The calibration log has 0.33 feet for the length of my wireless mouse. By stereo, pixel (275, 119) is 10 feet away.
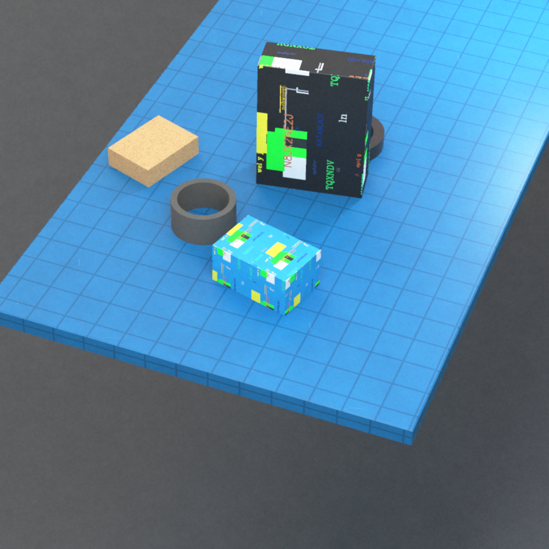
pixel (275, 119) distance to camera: 10 feet
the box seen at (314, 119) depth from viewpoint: 10 feet
